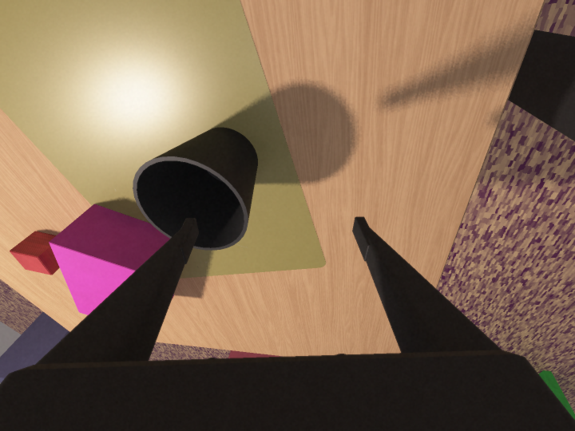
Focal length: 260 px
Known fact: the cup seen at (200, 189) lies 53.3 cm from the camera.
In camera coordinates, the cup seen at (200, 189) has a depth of 53.3 cm.
